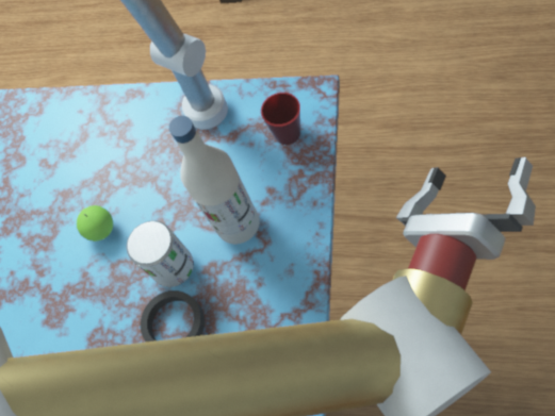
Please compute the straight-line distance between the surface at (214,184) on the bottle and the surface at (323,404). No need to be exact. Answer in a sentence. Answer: The segment joining the surface at (214,184) on the bottle and the surface at (323,404) has a length of 39 cm.
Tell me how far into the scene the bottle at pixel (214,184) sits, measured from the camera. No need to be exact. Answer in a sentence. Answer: The camera depth at the bottle at pixel (214,184) is 80 cm.
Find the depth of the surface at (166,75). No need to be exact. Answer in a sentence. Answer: Seen from the camera, the surface at (166,75) lies at a depth of 214 cm.
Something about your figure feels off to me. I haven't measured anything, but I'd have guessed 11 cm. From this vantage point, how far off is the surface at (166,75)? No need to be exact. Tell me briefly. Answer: The surface at (166,75) sits 214 cm from the camera.
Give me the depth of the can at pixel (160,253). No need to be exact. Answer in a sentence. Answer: The camera depth at the can at pixel (160,253) is 87 cm.
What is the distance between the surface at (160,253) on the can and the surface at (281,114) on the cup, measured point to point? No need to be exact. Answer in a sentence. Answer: A straight line from the surface at (160,253) on the can to the surface at (281,114) on the cup would be 34 cm long.
